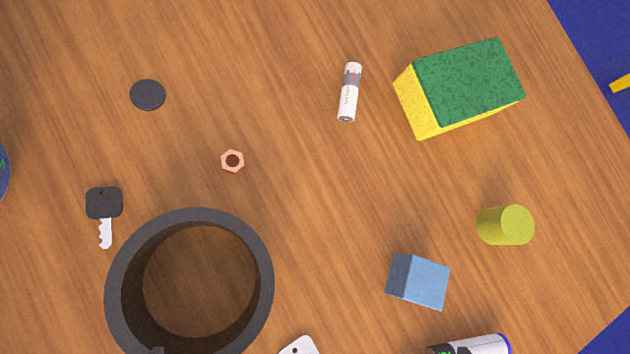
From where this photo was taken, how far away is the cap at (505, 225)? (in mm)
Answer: The cap at (505, 225) sits 275 millimeters from the camera.
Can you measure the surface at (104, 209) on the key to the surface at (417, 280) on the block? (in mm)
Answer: The surface at (104, 209) on the key and the surface at (417, 280) on the block are 224 millimeters apart.
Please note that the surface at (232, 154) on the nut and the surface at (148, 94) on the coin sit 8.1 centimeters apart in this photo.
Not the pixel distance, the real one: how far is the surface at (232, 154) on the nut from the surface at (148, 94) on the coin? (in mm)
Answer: The vector from the surface at (232, 154) on the nut to the surface at (148, 94) on the coin has a length of 81 millimeters.
